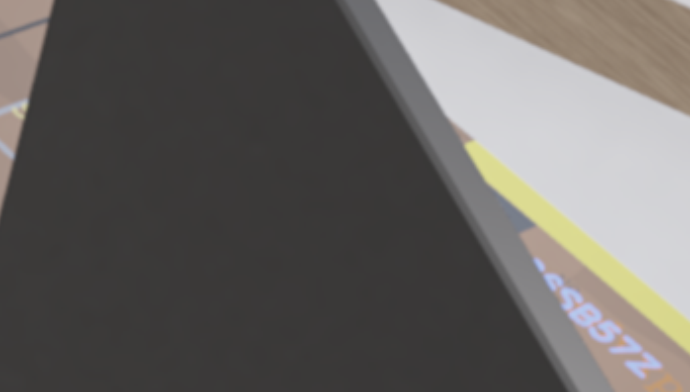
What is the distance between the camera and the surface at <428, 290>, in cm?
51.7 cm
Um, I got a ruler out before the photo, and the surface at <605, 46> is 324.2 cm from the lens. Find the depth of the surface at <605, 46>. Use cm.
324.2 cm
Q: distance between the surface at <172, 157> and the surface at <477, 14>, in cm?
259.2 cm
